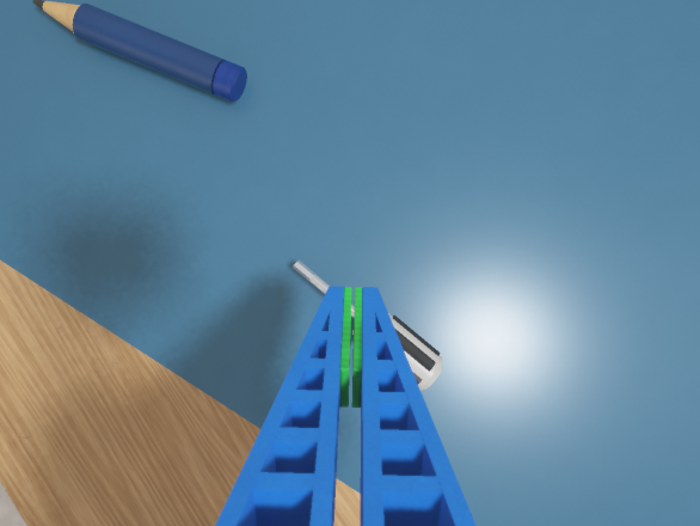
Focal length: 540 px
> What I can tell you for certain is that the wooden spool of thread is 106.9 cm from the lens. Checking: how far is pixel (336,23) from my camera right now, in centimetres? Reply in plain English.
Along the camera's viewing axis, pixel (336,23) is 26.7 cm out.
